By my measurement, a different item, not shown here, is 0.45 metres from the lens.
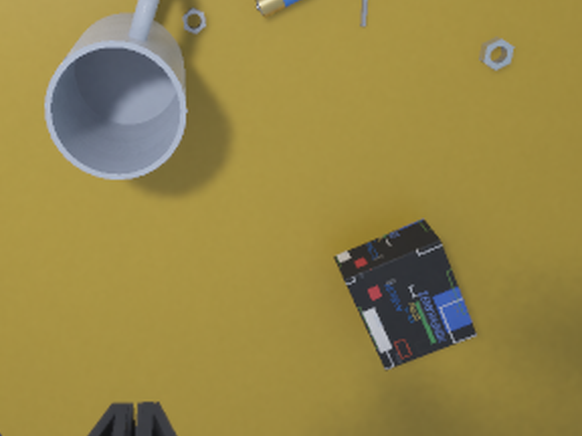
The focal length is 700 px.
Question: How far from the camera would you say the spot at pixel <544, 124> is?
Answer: Relative to the camera, the spot at pixel <544, 124> sits at a depth of 0.487 metres.

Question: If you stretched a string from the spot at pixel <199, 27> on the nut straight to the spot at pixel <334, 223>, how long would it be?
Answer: The distance from the spot at pixel <199, 27> on the nut to the spot at pixel <334, 223> is 0.162 metres.

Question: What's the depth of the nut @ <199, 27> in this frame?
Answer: In camera coordinates, the nut @ <199, 27> has a depth of 0.419 metres.

